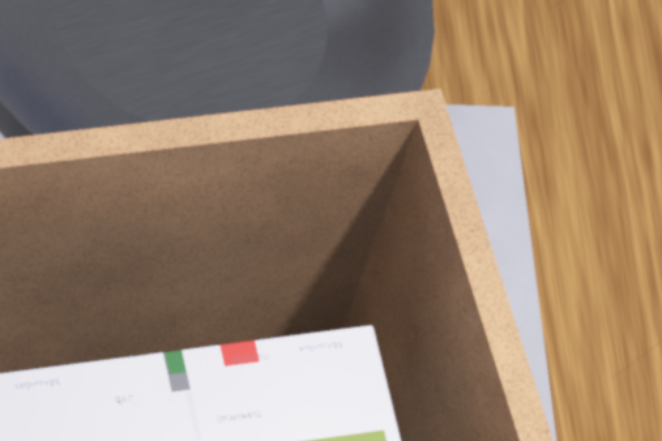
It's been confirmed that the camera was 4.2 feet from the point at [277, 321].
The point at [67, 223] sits 3.9 feet from the camera.
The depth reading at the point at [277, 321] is 4.2 feet.
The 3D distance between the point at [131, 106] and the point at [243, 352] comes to 0.7 feet.
